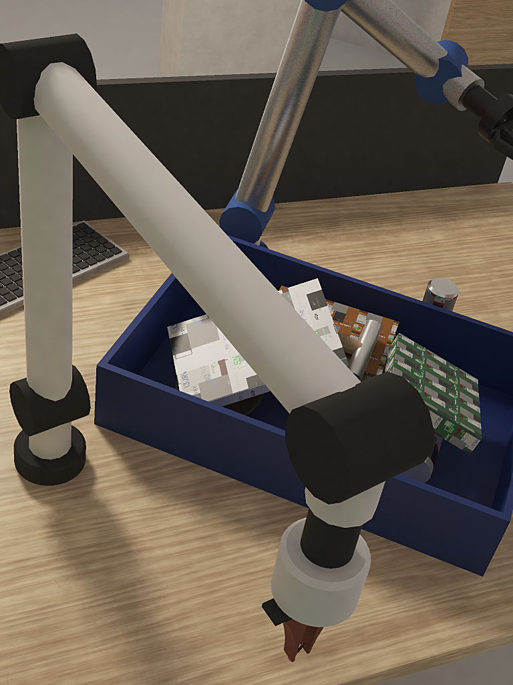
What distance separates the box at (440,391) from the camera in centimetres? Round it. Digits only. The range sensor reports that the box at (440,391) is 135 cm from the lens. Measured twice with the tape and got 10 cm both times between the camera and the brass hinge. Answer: 135
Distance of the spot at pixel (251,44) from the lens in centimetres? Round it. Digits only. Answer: 373
